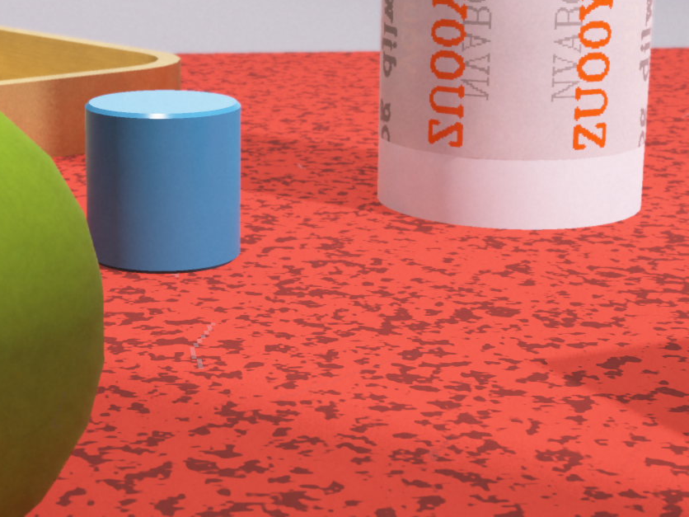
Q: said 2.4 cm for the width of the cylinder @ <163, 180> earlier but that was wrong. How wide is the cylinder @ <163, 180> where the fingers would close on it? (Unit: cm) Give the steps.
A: Distance ≈ 30.6 cm
Edge pixels: (86, 182), (240, 182)
Span in the image = 240 − 86 = 154 px
Focal length ≈ 1590 px
Actual span = distance × span in the image ÷ focal length = 30.6 × 154 ÷ 1590 = 3.0 cm
